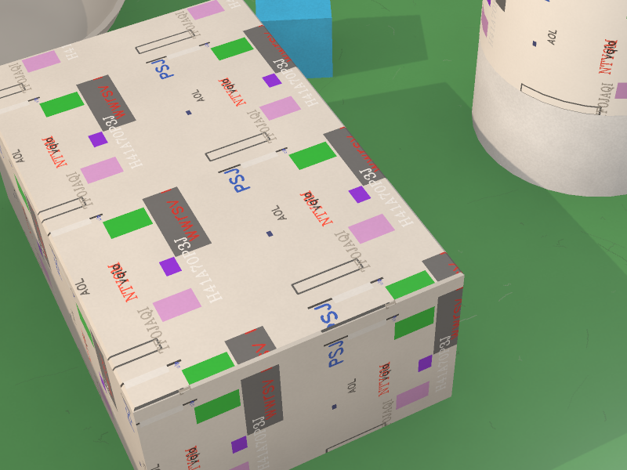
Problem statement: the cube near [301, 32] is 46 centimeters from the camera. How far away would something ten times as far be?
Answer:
460 centimeters
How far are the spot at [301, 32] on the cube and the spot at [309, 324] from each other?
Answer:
18.2 centimeters
